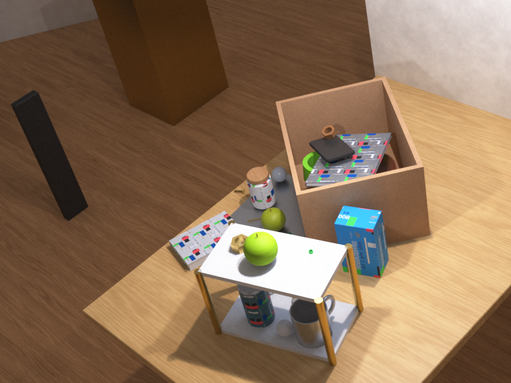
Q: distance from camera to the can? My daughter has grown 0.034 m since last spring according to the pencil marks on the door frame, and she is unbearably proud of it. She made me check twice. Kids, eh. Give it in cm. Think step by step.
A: Physical size ≈ 6.5 cm
Endpoints: (243, 308), (270, 299)
Size in the image = √((270 - 243)² + (308 - 299)²) = 28 px
Focal length ≈ 850 px
Distance from the camera = focal length × physical size / size in the image = 850 × 6.5 / 28 = 197.3 cm
